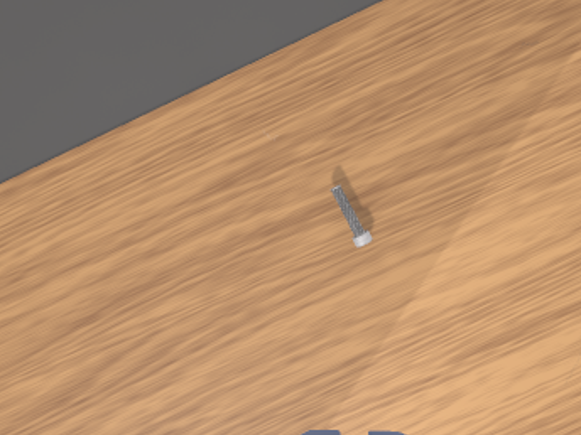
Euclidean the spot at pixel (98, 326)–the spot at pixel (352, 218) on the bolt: 10 centimeters
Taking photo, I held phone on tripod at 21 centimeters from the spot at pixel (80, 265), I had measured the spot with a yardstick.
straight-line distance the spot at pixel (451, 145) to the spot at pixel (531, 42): 4 centimeters
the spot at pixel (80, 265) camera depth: 21 centimeters
